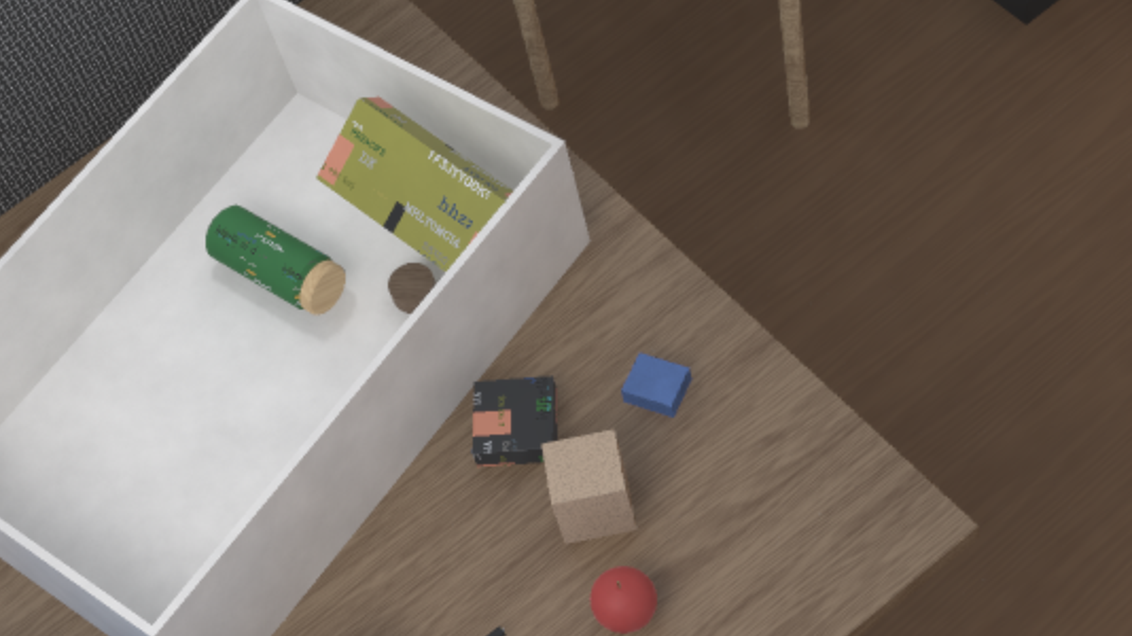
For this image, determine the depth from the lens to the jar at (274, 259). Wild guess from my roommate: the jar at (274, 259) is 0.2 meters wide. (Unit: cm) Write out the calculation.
Physical size ≈ 5.8 cm
Opposite edges: (261, 284), (289, 234)
Size in the image = √((289 - 261)² + (284 - 234)²) = 57 px
Focal length ≈ 2080 px
Distance = focal length × physical size / size in the image = 2080 × 5.8 / 57 = 211.6 cm
